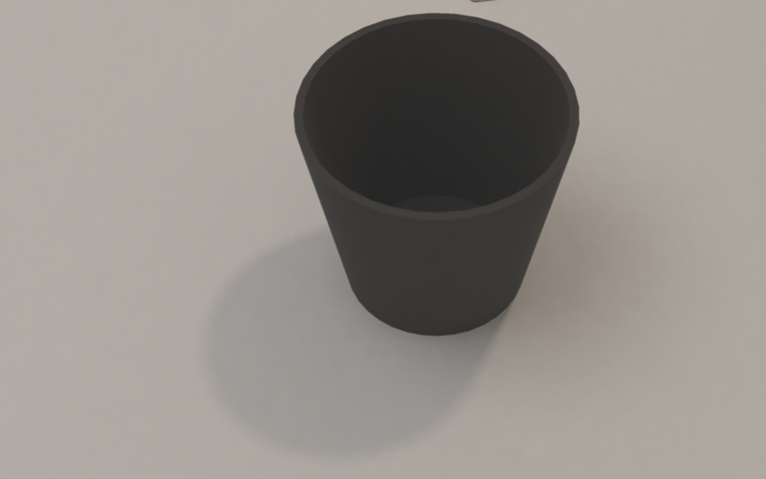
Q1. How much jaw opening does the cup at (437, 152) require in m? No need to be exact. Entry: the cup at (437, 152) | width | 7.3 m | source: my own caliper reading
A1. It looks closer to 0.09 m, so I'd double-check that 7.3 m.

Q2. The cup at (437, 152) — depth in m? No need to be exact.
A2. Roughly 0.54 m

